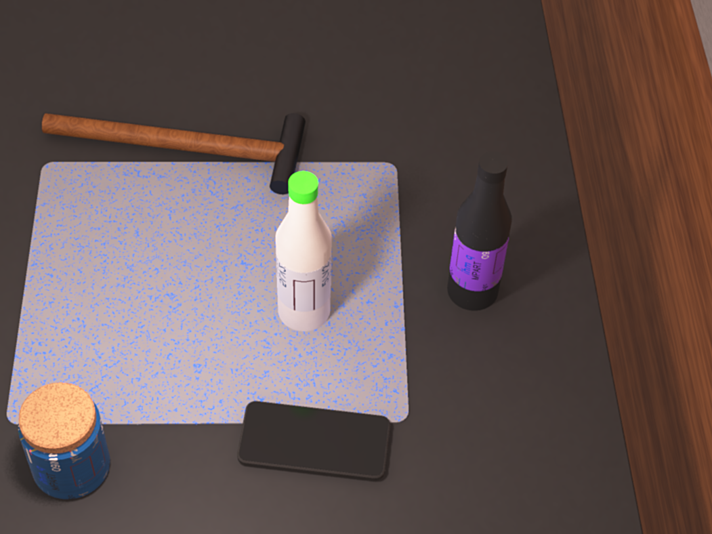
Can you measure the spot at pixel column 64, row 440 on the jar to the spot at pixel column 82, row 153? About 0.5 m, straight-line.
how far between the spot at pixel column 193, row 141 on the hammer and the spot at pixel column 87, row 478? I get 0.5 m.
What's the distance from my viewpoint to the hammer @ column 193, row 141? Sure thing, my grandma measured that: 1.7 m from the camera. 1.7 m from the camera.
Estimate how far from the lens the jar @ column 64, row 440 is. 1.4 m.
